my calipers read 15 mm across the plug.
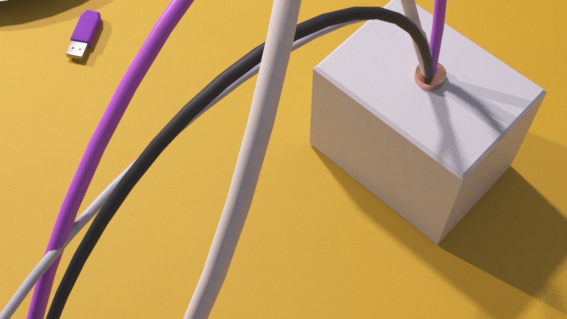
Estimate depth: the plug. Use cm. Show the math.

Physical size ≈ 1.5 cm (given)
Edge pixels: (74, 30), (94, 39)
Size in pixels = √((94 − 74)² + (39 − 30)²) = 22 px
Focal length ≈ 800 px
Depth = focal length × physical size ÷ size in pixels = 800 × 1.5 ÷ 22 = 54.5 cm
